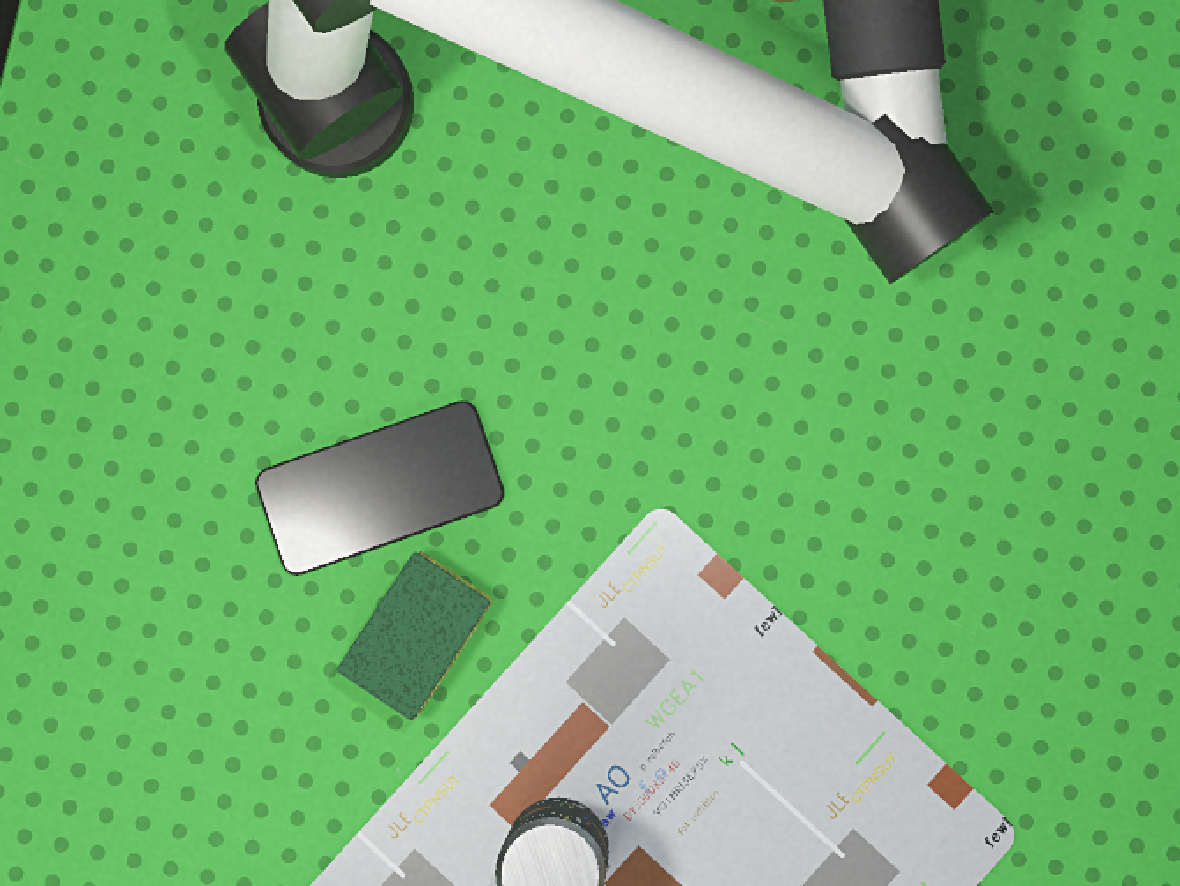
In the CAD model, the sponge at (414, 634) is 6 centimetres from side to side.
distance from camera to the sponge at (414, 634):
167 centimetres
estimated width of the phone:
7 centimetres
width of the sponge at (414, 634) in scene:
6 centimetres
